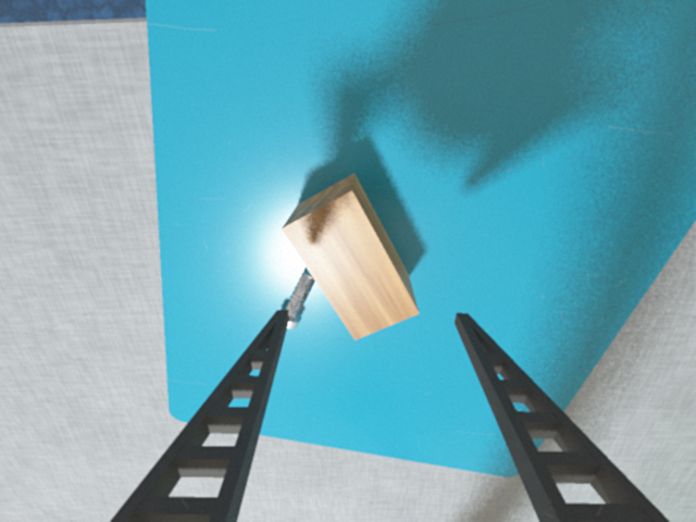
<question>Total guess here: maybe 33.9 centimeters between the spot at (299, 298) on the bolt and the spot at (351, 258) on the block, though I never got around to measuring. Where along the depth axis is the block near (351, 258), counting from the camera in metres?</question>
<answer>0.163 metres</answer>
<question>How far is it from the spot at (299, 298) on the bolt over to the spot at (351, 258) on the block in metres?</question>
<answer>0.062 metres</answer>
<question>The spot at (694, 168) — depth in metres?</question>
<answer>0.178 metres</answer>
